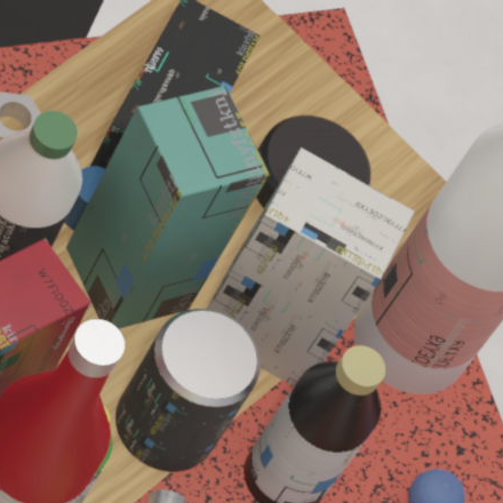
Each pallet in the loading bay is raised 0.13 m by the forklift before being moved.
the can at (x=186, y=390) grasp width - 0.07 m.
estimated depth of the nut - 2.34 m.
